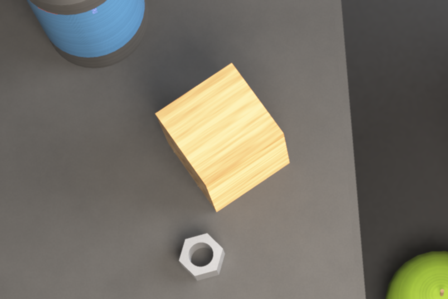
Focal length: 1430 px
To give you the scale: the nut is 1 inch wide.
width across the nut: 1 inch
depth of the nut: 30 inches
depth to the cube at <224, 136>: 29 inches
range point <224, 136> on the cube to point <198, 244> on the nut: 2.5 inches
